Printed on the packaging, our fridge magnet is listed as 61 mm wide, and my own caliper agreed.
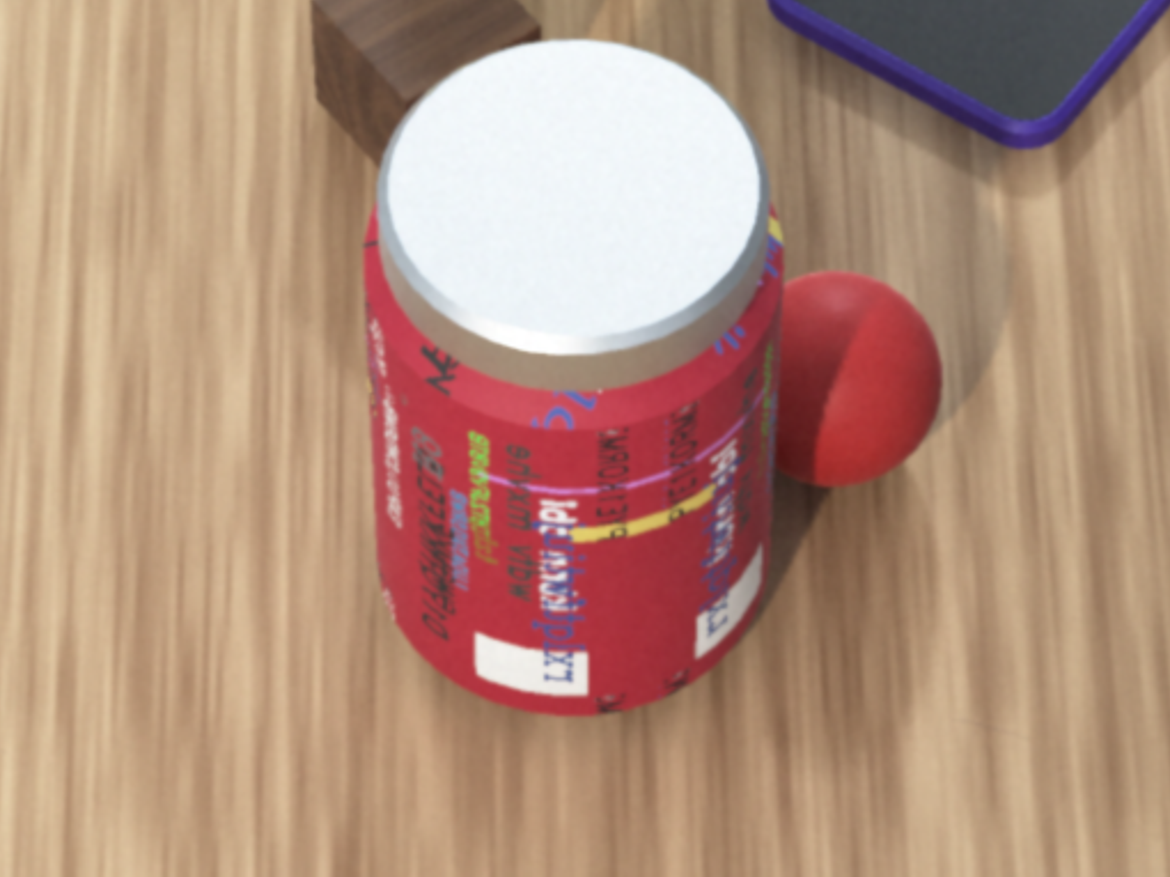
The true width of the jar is 70 mm.
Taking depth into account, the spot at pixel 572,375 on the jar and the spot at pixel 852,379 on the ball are 102 mm apart.
